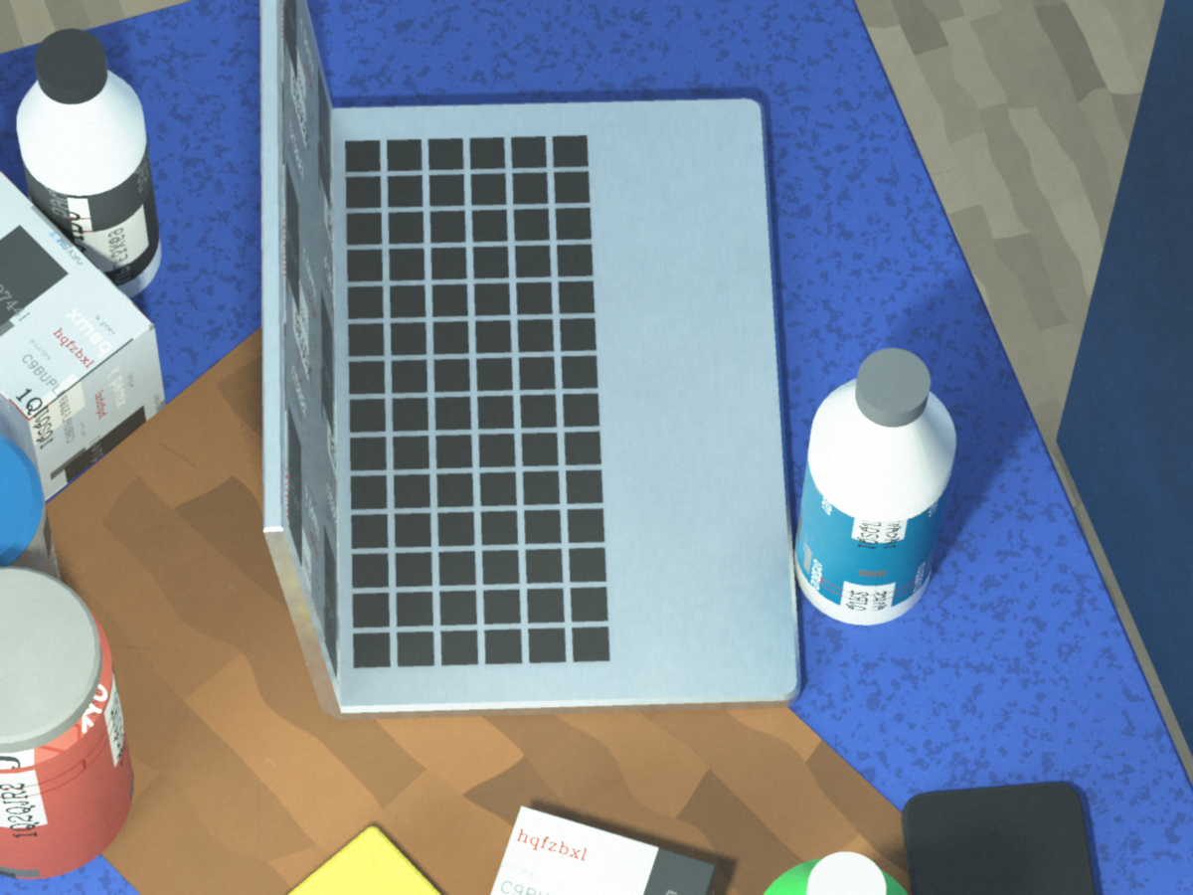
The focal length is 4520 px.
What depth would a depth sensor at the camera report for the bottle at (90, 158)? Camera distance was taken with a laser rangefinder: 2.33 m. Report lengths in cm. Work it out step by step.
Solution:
Distance ≈ 233.0 cm, as given
There's nothing to calculate: the depth is 233.0 cm.
